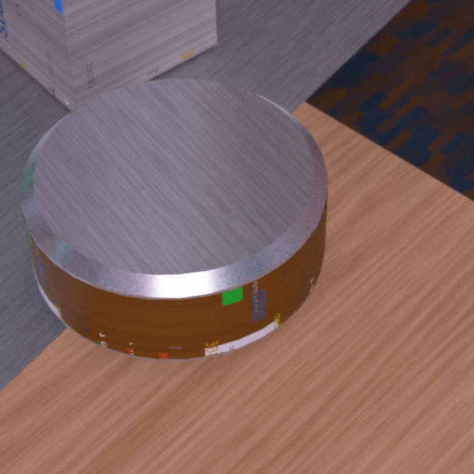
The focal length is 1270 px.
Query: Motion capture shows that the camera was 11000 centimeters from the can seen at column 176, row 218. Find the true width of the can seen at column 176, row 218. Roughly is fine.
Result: 8 centimeters
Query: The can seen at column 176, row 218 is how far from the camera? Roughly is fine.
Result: Roughly 34 centimeters. The 11000 centimeters figure must have the wrong number or unit.
